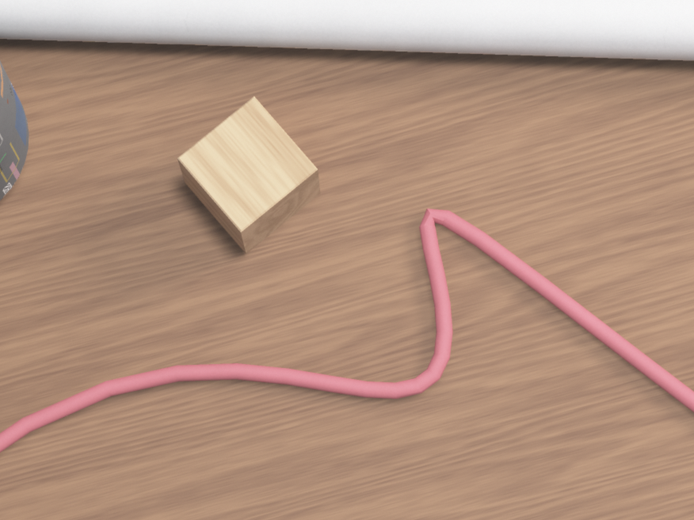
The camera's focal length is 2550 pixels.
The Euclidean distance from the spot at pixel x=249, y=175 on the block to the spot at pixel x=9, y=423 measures 10.5 cm.
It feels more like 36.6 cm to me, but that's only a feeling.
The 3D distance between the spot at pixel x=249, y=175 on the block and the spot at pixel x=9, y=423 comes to 10.5 cm.
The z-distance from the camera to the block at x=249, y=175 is 75.2 cm.
